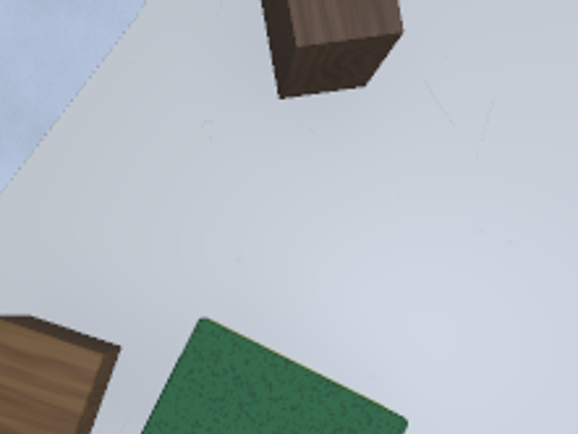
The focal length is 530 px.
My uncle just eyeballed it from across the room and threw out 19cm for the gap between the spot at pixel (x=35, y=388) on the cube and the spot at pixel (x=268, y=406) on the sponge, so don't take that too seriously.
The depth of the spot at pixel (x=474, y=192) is 26cm.
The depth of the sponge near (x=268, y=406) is 20cm.
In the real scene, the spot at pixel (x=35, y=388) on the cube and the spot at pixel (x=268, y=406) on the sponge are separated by 9cm, point to point.
